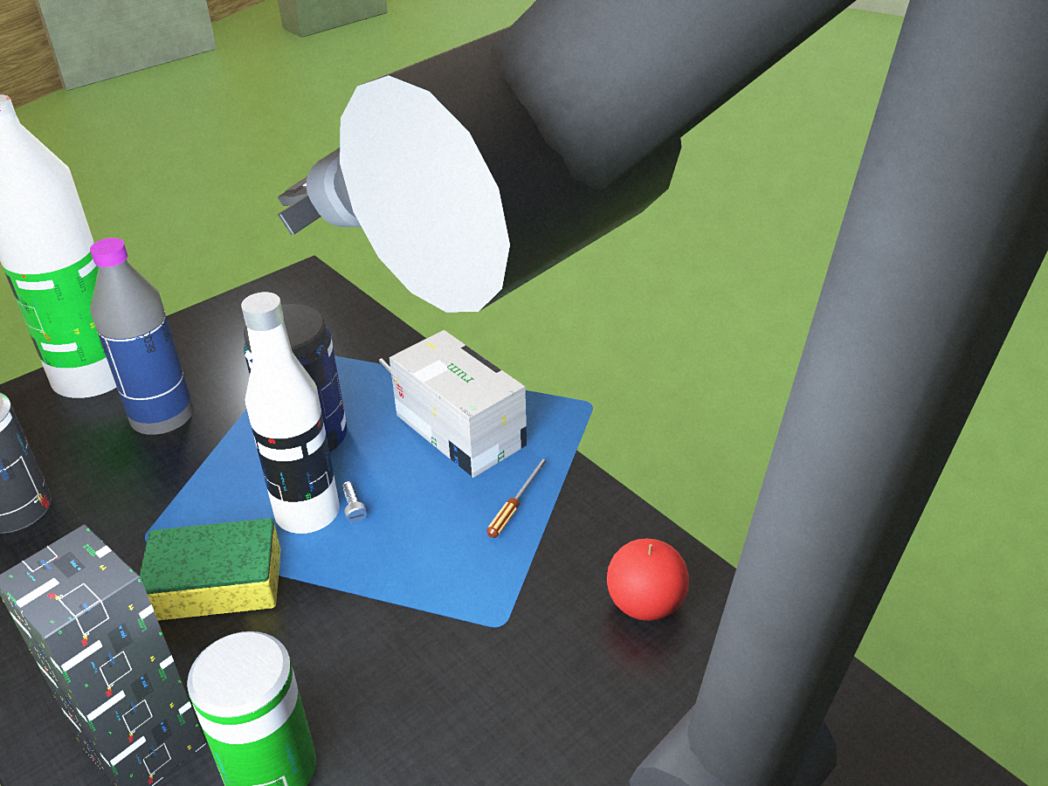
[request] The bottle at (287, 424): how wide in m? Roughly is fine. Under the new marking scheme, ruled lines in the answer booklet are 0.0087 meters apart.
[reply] 0.06 meters
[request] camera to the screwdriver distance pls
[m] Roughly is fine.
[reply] 0.92 meters
